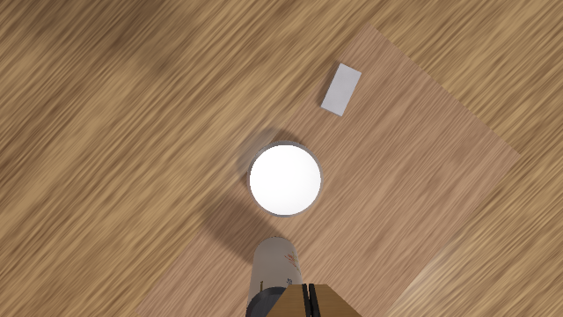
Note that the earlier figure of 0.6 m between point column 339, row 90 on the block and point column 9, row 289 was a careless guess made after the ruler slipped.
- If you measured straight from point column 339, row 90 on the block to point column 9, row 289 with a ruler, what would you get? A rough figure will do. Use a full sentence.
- The straight-line distance between point column 339, row 90 on the block and point column 9, row 289 is 0.46 m.
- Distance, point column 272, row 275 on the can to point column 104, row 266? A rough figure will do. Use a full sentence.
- Measured point to point, point column 272, row 275 on the can and point column 104, row 266 are 0.23 m apart.
